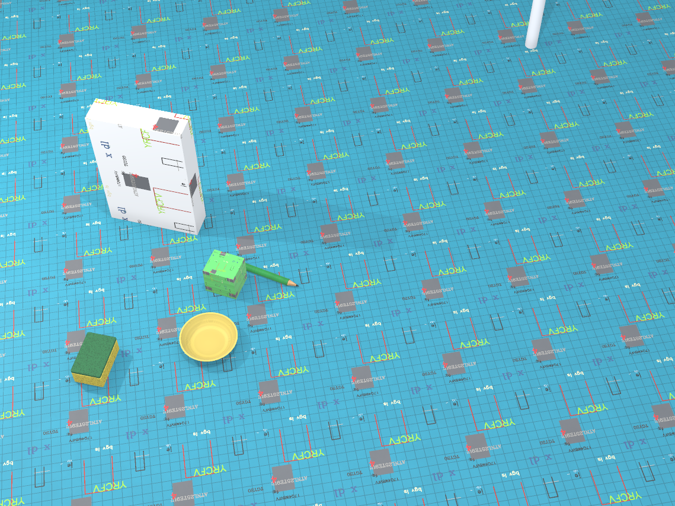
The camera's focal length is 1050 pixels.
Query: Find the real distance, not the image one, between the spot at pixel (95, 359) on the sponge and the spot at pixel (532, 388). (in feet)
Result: 2.6 ft
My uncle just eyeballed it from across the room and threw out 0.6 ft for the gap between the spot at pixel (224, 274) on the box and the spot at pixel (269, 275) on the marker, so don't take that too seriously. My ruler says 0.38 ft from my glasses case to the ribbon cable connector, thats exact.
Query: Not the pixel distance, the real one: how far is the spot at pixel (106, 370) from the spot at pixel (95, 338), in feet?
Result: 0.2 ft
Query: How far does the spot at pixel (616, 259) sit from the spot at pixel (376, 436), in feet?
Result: 2.1 ft
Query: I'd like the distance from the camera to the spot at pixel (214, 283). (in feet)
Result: 6.7 ft
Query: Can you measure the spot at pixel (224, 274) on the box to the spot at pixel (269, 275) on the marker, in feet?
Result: 0.3 ft
